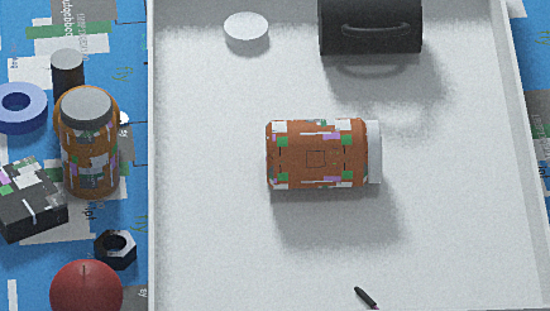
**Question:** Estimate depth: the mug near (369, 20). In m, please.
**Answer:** 2.46

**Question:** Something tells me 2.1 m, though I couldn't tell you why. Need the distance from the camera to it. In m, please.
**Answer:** 2.46

